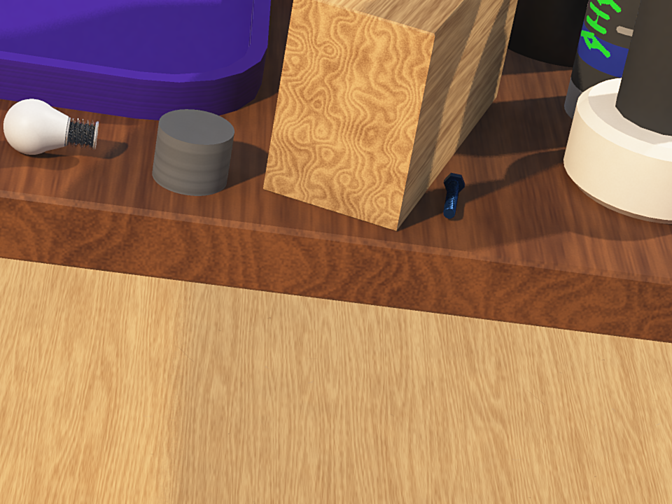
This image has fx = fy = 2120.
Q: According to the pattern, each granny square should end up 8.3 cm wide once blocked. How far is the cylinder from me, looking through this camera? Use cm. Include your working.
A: True size ≈ 2.9 cm
Edges: (155, 147), (229, 158)
Apparent size = √((229 − 155)² + (158 − 147)²) = 75 px
Depth = focal length × true size ÷ apparent size = 2120 × 2.9 ÷ 75 = 82.0 cm
